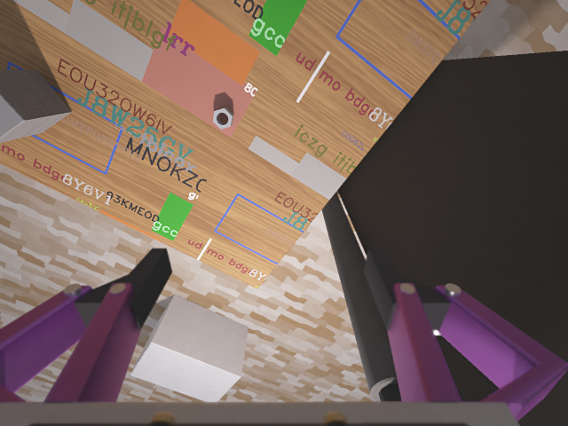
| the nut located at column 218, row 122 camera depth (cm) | 29.4 |
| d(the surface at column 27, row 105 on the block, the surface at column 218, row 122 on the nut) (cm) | 17.2 |
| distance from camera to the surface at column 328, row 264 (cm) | 153.2 |
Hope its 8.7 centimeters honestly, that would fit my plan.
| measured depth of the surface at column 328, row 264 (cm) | 153.2 |
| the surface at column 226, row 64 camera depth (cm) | 27.5 |
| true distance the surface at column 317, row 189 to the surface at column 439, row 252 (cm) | 41.6 |
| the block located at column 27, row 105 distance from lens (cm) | 25.1 |
